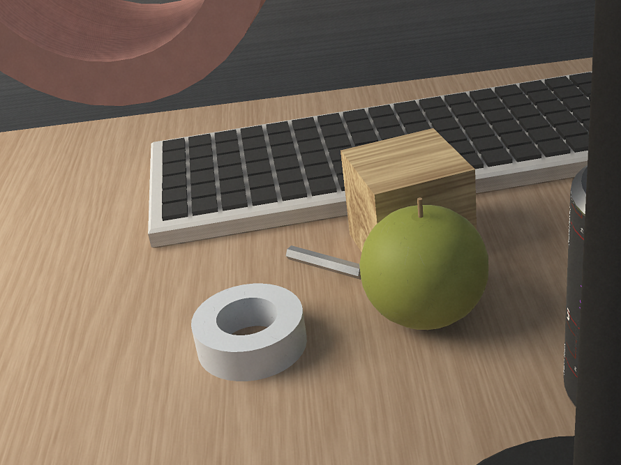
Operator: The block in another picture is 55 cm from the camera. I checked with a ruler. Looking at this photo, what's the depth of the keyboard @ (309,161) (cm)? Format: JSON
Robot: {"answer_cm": 62.6}
